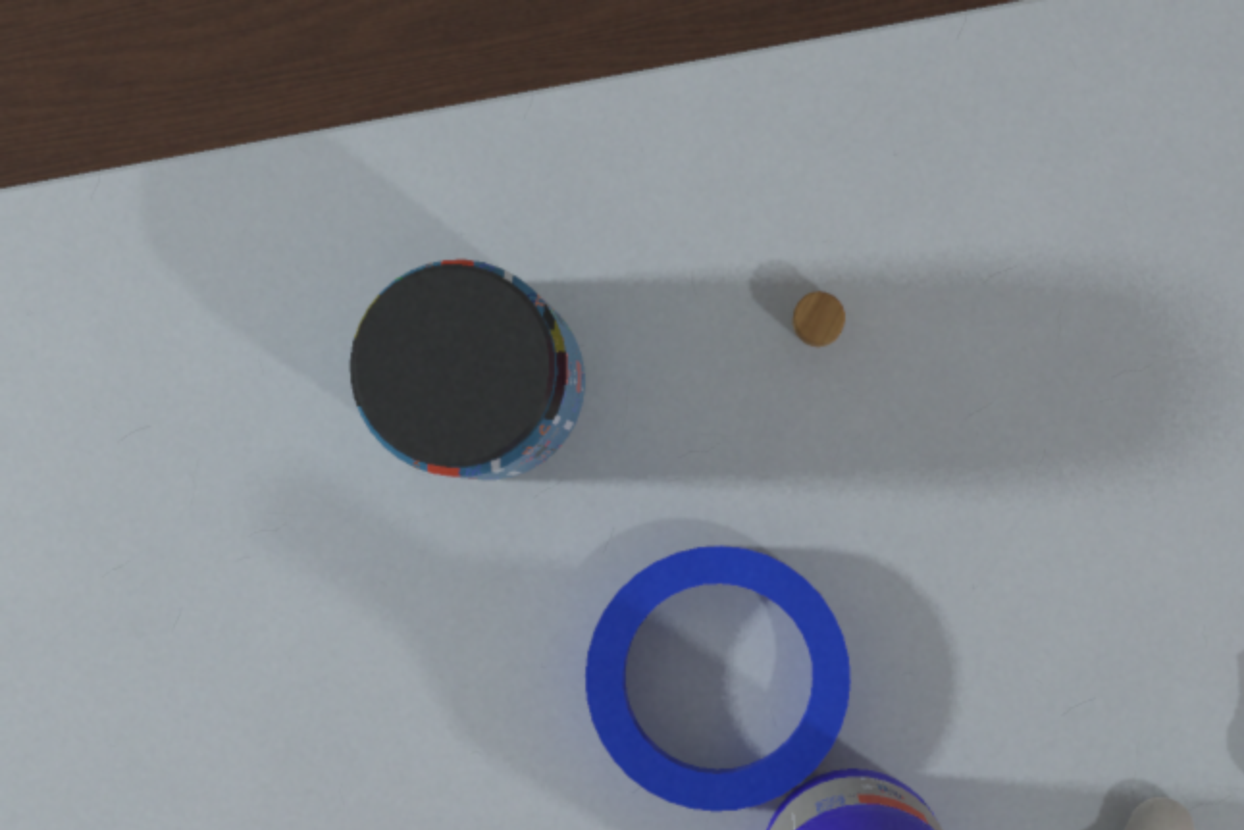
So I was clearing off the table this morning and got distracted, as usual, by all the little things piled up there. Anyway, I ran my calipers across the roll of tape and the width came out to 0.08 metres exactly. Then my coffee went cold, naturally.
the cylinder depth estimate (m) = 0.91
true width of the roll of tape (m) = 0.08
